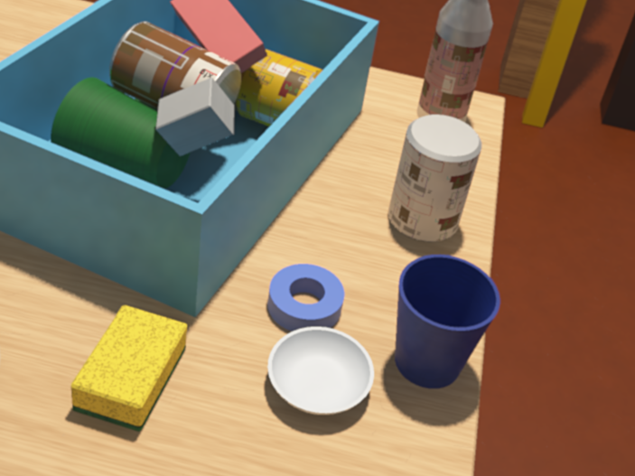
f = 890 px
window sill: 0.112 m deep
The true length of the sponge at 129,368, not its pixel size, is 0.09 m.
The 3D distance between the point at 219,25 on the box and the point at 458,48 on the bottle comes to 0.264 m.
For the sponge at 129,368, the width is 0.061 m.
